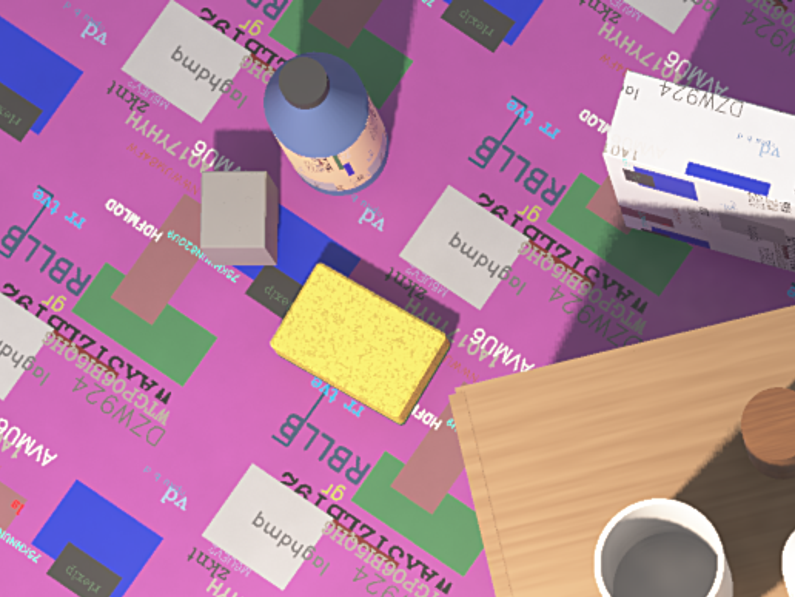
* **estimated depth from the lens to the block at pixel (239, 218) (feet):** 10
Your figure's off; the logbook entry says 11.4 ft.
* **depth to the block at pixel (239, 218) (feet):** 11.4
